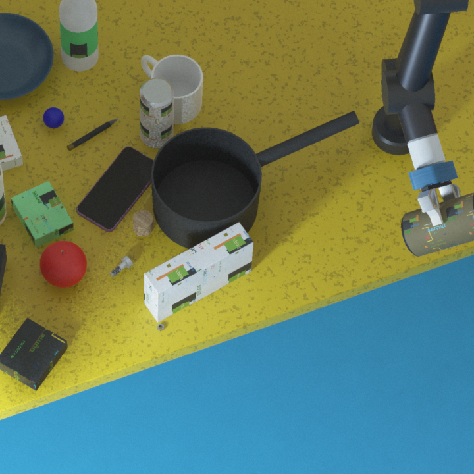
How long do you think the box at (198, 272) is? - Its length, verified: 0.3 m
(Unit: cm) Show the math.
Physical size ≈ 30.0 cm (given)
No estimate is needed, so the answer is 30.0 cm.
